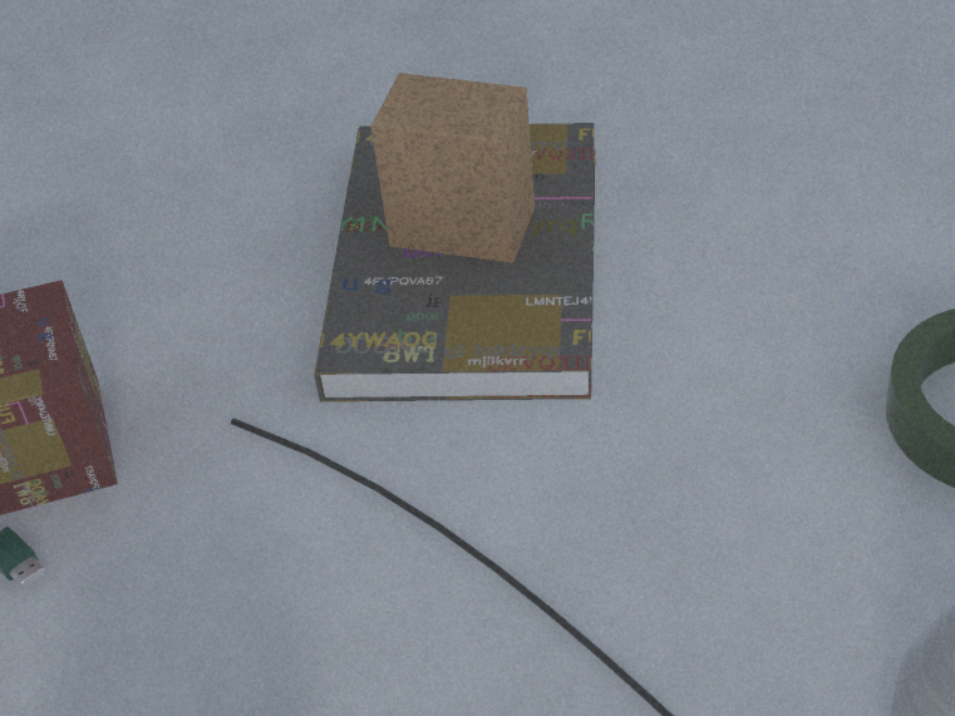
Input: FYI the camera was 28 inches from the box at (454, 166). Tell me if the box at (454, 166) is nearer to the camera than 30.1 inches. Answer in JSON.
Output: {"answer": true}
